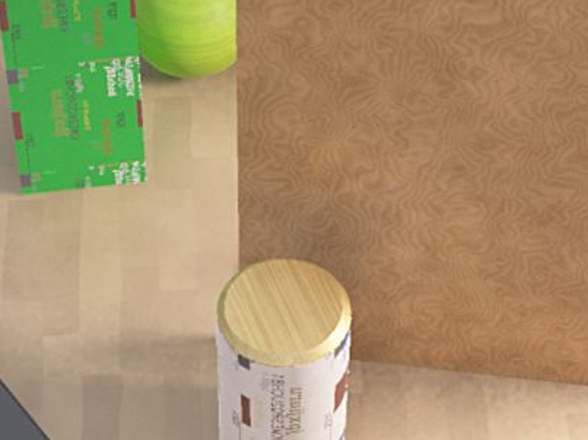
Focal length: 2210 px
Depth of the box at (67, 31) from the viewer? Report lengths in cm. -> 117.9 cm
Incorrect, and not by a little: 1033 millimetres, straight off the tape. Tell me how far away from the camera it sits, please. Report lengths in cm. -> 103.3 cm
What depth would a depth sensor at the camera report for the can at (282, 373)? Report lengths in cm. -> 93.5 cm
